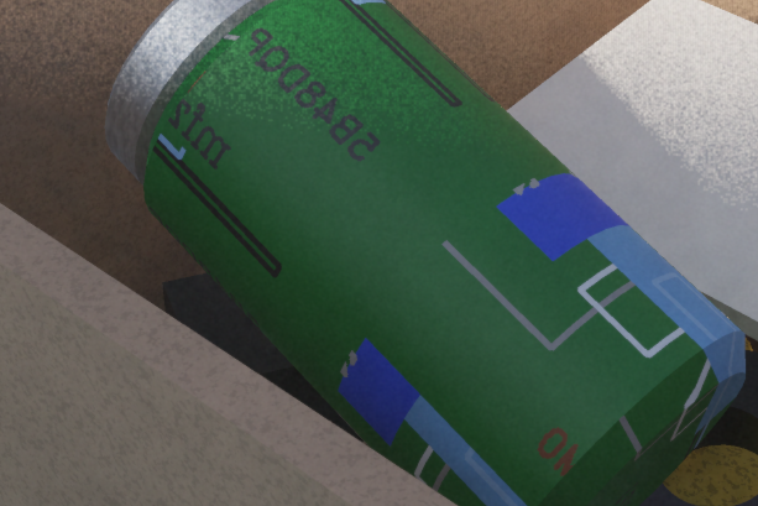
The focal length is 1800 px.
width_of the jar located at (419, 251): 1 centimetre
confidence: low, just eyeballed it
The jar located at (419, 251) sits 36.2 centimetres from the camera.
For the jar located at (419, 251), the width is 7.1 centimetres.
